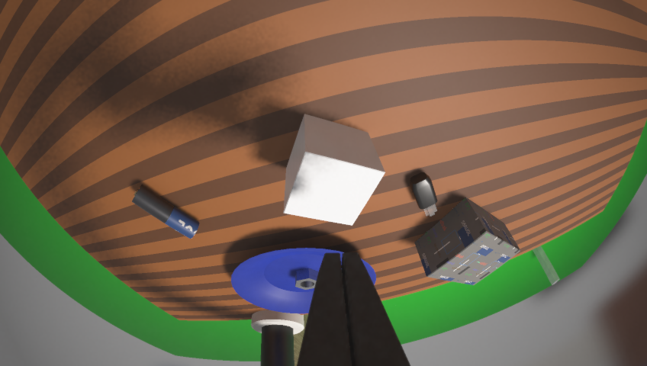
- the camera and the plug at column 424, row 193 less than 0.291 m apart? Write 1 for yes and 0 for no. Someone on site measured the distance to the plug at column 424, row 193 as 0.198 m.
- 1
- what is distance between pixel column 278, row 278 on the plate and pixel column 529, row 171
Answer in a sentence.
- It comes to 0.311 m.
